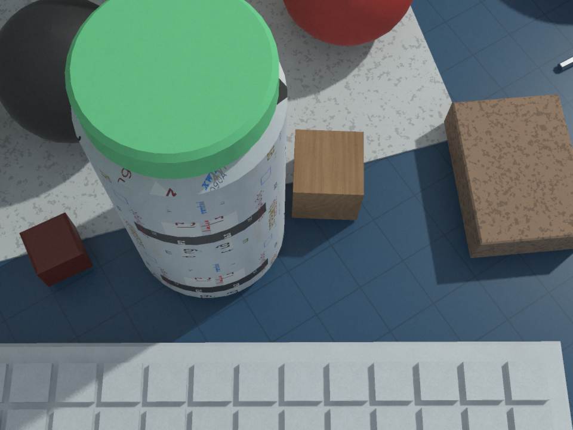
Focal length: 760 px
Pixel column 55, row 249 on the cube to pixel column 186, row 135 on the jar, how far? 14.2 centimeters
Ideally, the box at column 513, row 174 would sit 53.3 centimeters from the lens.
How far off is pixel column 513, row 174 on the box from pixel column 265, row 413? 15.5 centimeters
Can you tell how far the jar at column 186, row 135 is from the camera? 21.4 centimeters
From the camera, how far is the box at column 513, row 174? 34.7 centimeters
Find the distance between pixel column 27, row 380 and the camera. 31.6 centimeters
